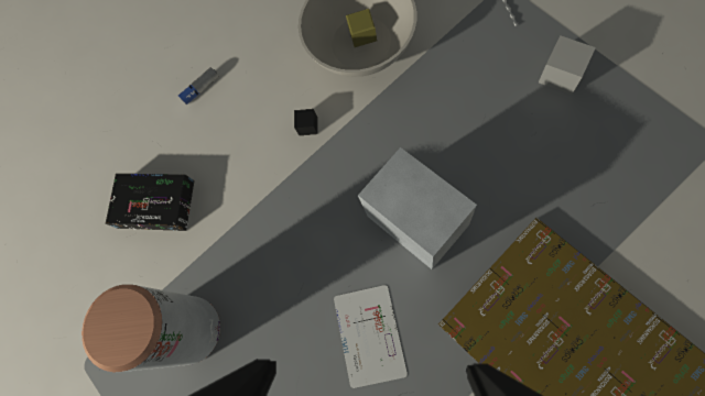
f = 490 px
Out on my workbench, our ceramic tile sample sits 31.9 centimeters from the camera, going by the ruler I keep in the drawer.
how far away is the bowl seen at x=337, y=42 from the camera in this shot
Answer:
55.6 centimeters
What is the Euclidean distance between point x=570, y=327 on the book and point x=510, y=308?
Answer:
5.2 centimeters
